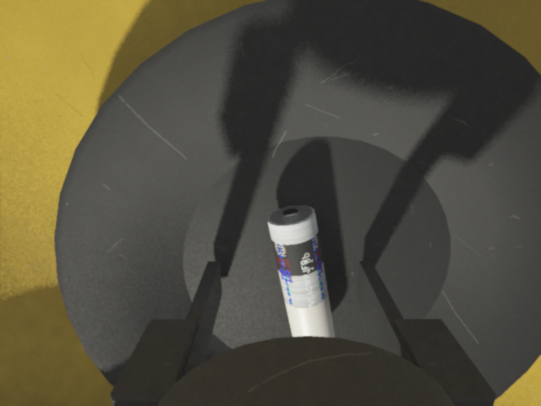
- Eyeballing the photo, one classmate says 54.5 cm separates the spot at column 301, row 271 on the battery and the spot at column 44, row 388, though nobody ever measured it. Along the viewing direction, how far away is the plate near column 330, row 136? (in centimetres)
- 13.8 cm
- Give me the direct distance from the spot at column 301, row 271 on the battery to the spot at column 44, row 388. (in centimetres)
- 17.7 cm
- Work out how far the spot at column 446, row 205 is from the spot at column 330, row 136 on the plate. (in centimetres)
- 6.5 cm
